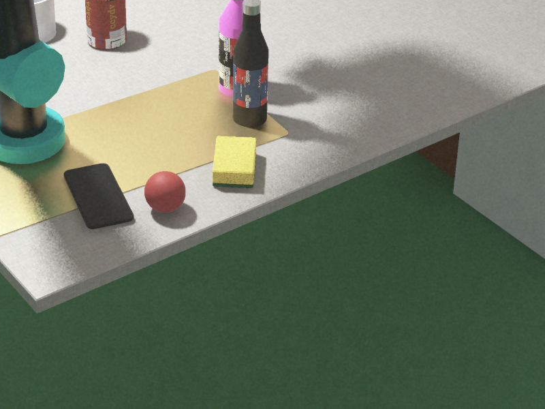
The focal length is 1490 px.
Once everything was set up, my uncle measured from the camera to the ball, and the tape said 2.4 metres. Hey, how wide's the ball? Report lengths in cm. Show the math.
Depth ≈ 240.0 cm (given)
Opposite edges: (144, 191), (185, 191)
Span in pixels = 185 − 144 = 41 px
Physical span = depth × span in pixels ÷ focal length = 240.0 × 41 ÷ 1490 = 6.6 cm
